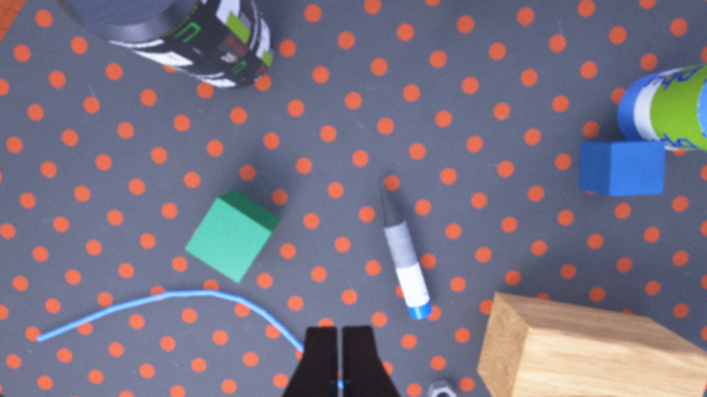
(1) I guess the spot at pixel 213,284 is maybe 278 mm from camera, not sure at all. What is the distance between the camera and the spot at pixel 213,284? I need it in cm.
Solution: That's 27.4 centimeters.
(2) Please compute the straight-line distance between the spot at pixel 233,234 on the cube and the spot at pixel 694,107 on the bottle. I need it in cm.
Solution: Estimated: 25.2 centimeters.
